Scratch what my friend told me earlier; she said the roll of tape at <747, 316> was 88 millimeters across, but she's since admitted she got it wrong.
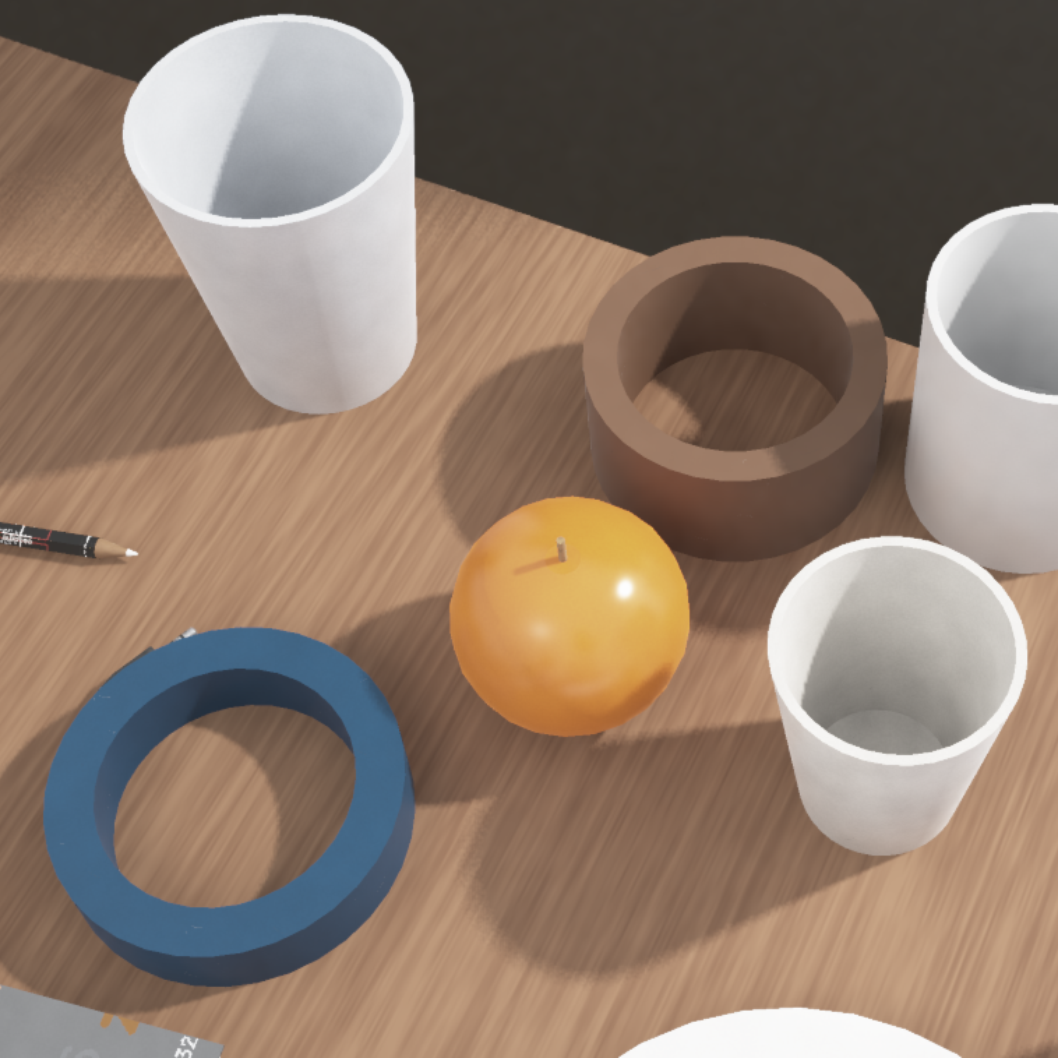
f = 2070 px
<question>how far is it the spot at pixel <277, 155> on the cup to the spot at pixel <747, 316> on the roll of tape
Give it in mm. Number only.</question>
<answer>168</answer>
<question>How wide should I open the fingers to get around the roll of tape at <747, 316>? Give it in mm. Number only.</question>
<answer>94</answer>
